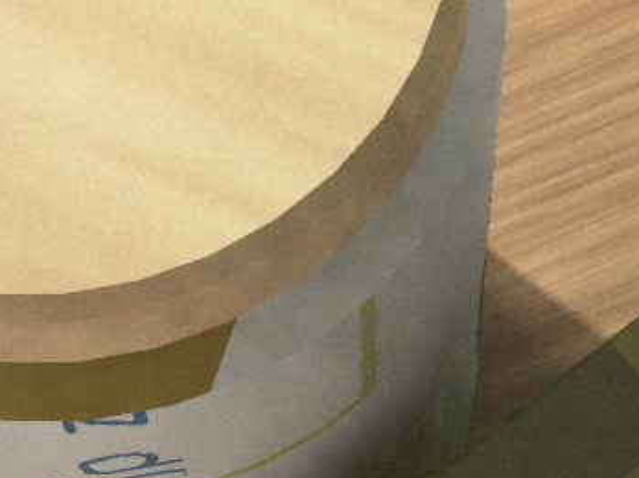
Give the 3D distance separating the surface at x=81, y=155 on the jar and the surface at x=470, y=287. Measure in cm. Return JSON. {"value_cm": 7.5}
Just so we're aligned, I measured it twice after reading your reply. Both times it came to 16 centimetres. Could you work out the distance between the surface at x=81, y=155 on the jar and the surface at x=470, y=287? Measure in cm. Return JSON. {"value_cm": 16}
